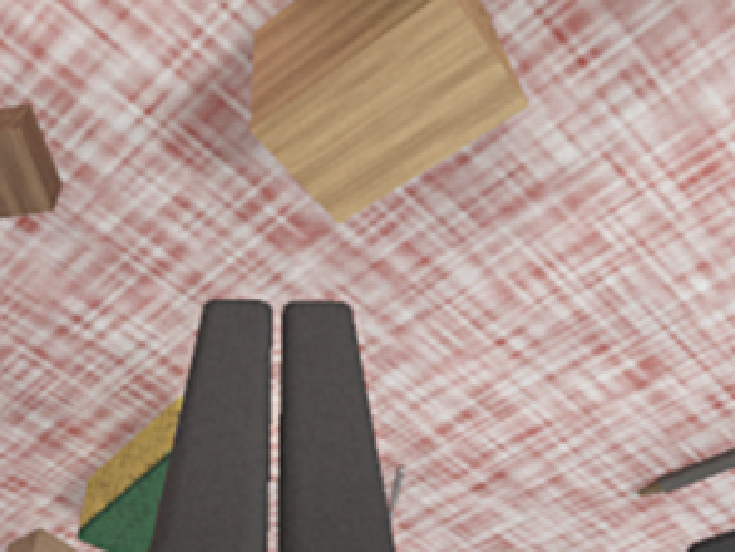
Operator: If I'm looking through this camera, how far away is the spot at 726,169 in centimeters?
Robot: Approx. 37.4 cm
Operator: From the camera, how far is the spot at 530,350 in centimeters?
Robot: Approx. 43.4 cm
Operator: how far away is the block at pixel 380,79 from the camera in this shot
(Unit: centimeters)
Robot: Approx. 25.4 cm
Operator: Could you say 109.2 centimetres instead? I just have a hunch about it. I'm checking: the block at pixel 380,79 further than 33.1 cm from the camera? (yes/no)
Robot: No
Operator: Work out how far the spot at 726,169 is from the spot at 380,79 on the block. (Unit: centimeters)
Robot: Approx. 18.5 cm
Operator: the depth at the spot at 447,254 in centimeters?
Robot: Approx. 39.1 cm
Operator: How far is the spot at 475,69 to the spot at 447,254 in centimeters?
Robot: Approx. 14.5 cm
